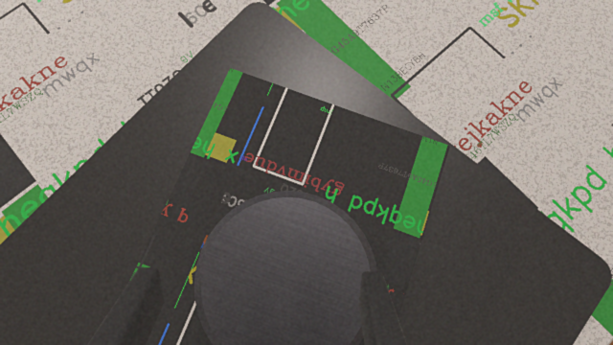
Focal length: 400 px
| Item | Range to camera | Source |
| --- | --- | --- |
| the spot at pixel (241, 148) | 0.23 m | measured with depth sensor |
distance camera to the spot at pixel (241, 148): 0.23 m.
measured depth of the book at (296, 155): 0.23 m.
